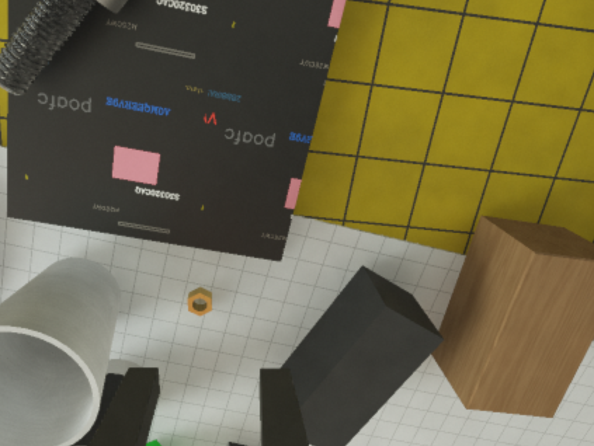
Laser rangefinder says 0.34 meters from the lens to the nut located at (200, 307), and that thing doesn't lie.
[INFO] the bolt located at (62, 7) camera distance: 0.216 meters.
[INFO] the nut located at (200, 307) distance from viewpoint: 0.34 meters.
